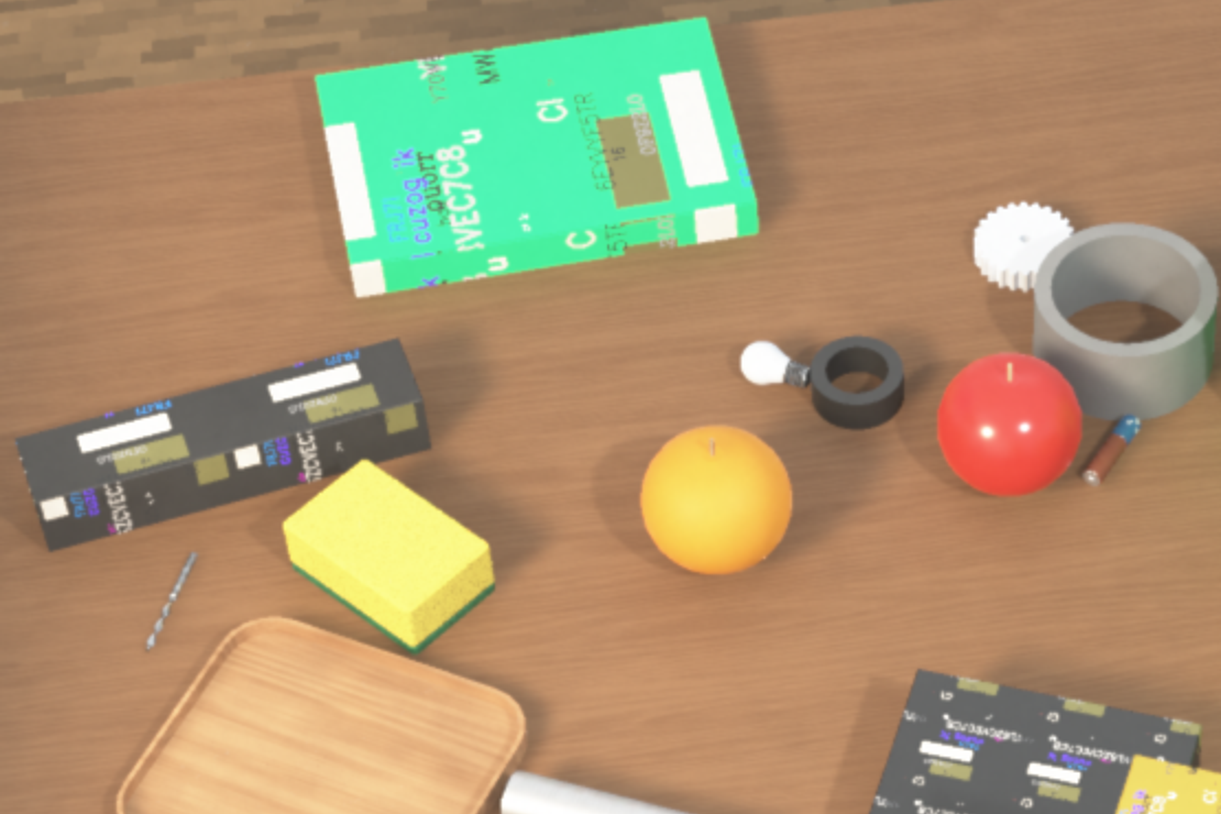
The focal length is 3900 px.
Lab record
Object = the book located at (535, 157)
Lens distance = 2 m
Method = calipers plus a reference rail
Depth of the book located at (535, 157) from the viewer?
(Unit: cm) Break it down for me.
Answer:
Depth ≈ 200.0 cm (from the question)
So the depth is 200.0 cm.
